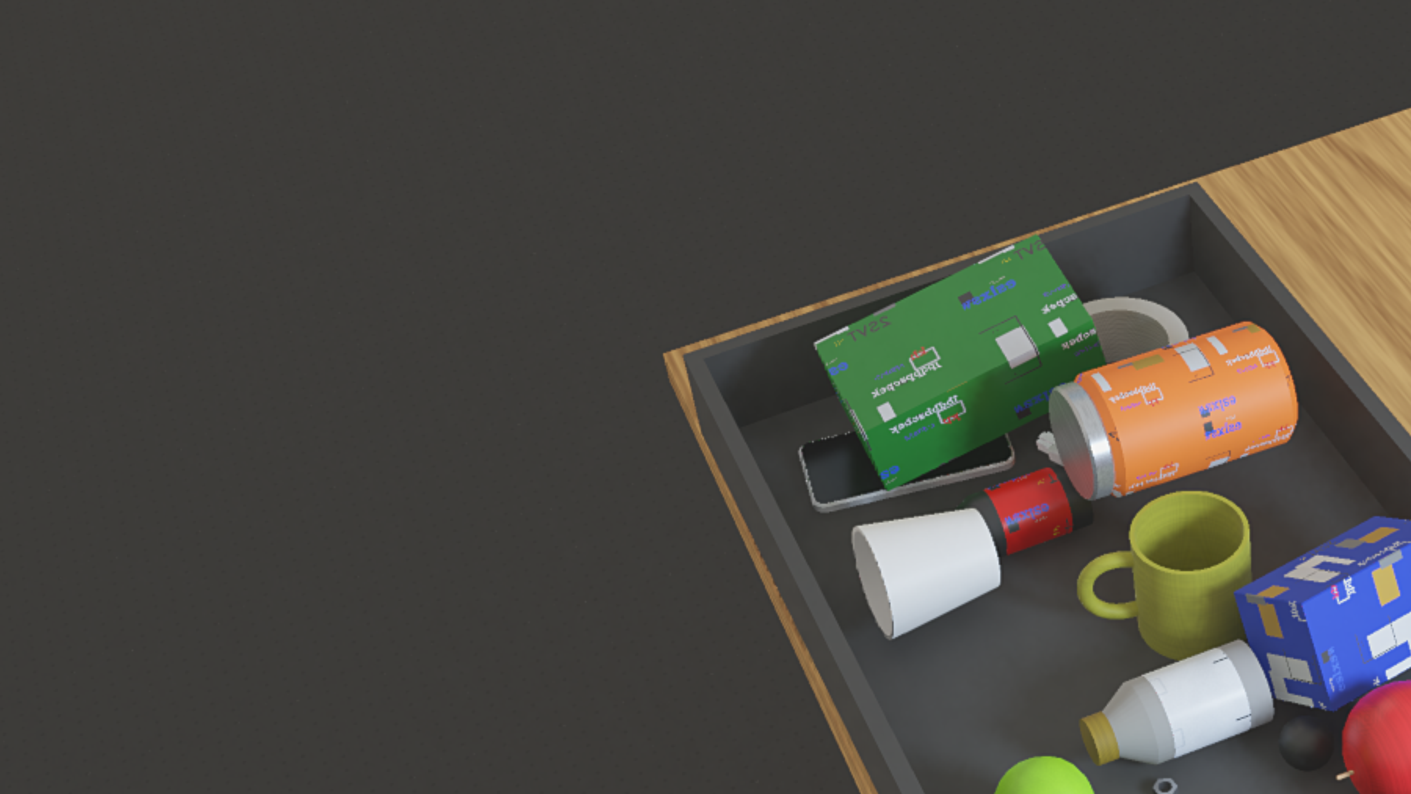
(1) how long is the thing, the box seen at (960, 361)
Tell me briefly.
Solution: Along its longest axis, the box seen at (960, 361) measures 0.17 m.
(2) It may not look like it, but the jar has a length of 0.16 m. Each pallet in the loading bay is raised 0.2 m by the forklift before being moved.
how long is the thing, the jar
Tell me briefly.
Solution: The span of the jar along its longest direction is 0.16 m.
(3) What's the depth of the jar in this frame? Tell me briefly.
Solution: The distance between the lens and the jar is 1.65 m.
